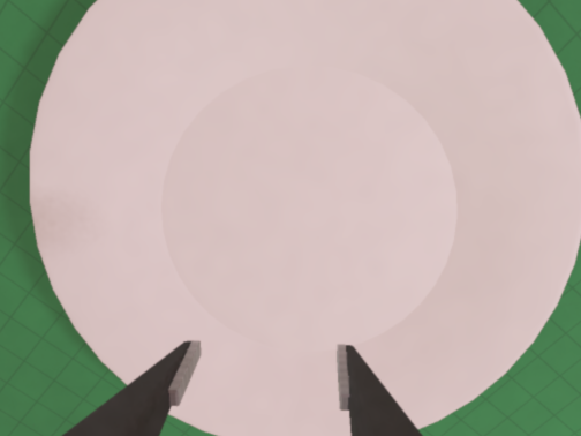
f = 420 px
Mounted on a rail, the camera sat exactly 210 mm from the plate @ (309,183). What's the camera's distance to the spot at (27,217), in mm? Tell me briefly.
228 mm from the camera.

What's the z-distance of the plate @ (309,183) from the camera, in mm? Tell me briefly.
Using the given value, 210 mm.

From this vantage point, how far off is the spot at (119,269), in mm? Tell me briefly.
220 mm.

